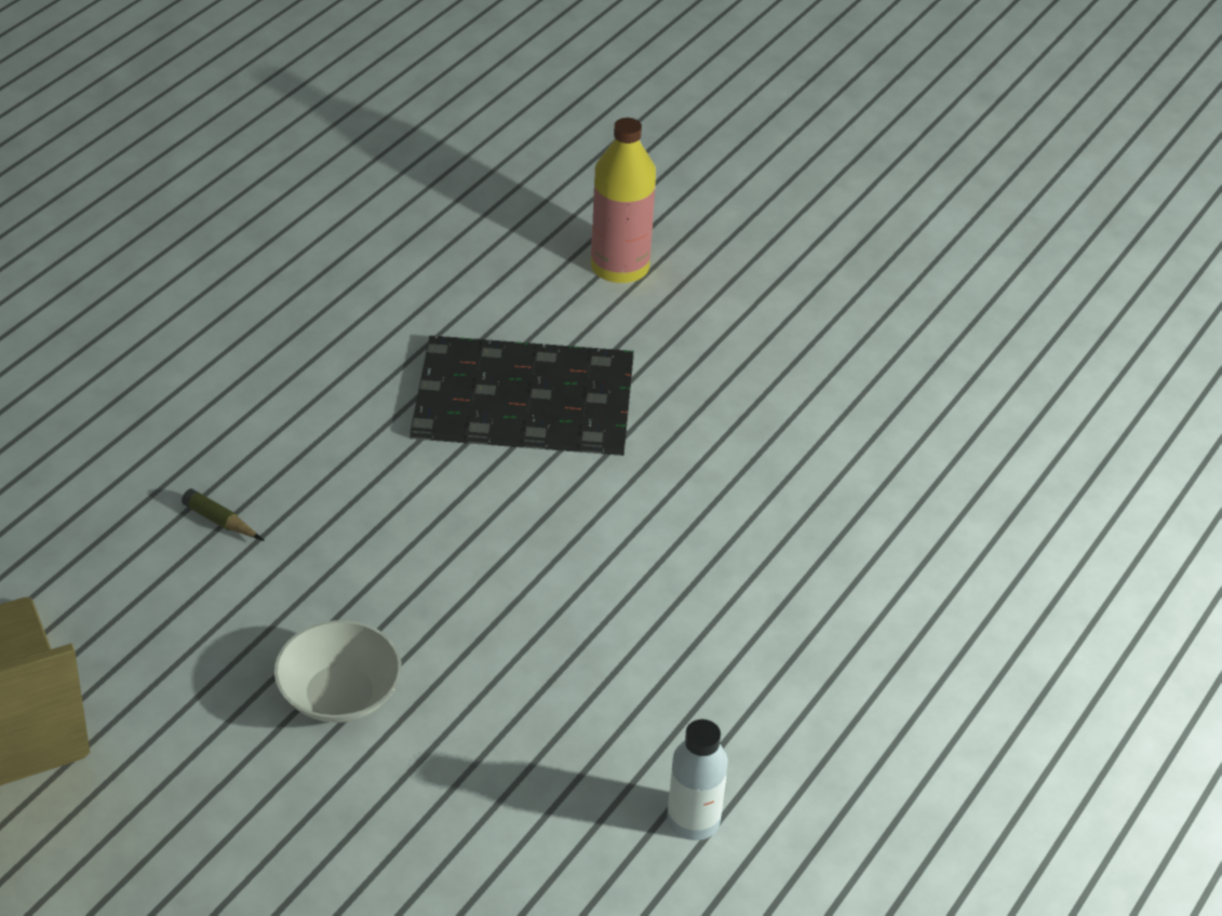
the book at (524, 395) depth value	2.3 m.
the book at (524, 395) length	0.22 m.
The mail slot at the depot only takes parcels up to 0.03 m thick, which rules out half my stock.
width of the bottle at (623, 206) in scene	0.07 m.
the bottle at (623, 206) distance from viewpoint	2.38 m.
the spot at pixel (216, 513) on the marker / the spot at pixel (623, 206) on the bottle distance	0.57 m.
